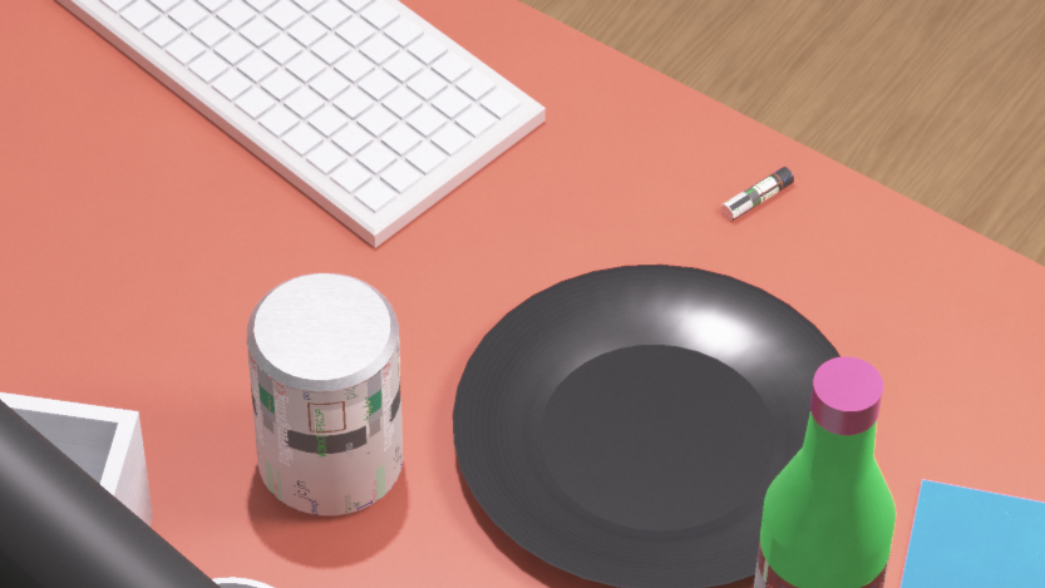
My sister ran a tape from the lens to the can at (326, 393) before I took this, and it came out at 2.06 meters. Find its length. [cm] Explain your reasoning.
Depth = 206.0 cm, as given
Edge pixels: (319, 273), (332, 516)
Size in pixels = √((332 − 319)² + (516 − 273)²) = 243 px
Focal length ≈ 3300 px
Actual size = depth × size in pixels / focal length = 206.0 × 243 / 3300 = 15.2 cm
